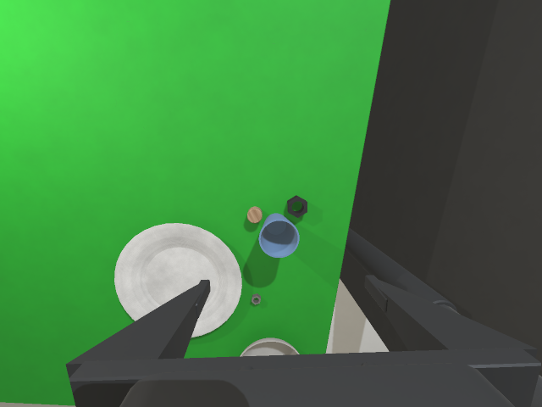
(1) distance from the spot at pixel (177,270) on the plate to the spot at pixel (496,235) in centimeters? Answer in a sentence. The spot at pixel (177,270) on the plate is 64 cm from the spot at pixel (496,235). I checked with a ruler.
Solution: A string stretched from the spot at pixel (177,270) on the plate to the spot at pixel (496,235) would measure 64 cm.
